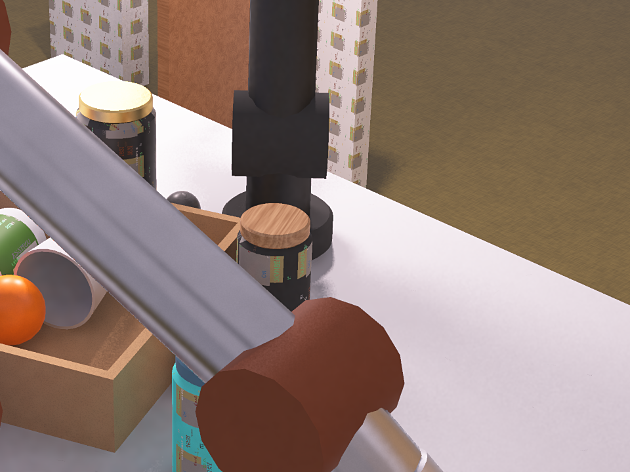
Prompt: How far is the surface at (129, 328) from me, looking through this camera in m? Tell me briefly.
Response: The scene depth at the surface at (129, 328) is 1.6 m.

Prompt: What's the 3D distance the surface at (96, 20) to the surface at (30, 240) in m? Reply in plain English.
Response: Straight-line distance, the surface at (96, 20) to the surface at (30, 240): 2.38 m.

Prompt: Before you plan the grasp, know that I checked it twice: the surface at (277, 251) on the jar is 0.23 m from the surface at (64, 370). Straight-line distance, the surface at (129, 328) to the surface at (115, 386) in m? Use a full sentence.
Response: Between the surface at (129, 328) and the surface at (115, 386), the distance is 0.19 m.

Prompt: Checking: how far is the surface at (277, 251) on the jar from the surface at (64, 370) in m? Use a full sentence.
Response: The surface at (277, 251) on the jar and the surface at (64, 370) are 0.23 m apart.

